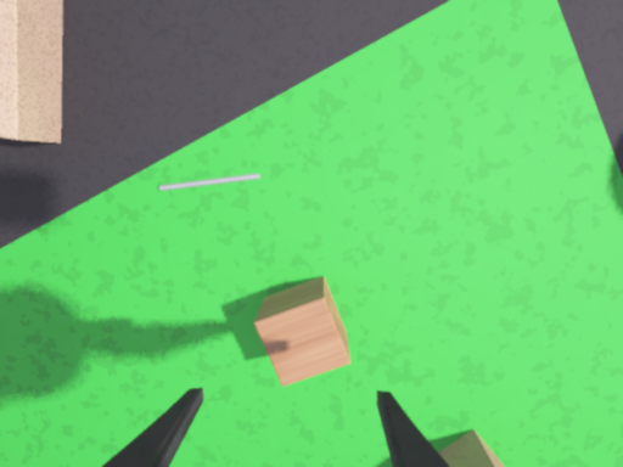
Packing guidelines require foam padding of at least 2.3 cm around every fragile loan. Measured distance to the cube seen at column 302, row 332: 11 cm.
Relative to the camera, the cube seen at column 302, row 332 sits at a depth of 11 cm.
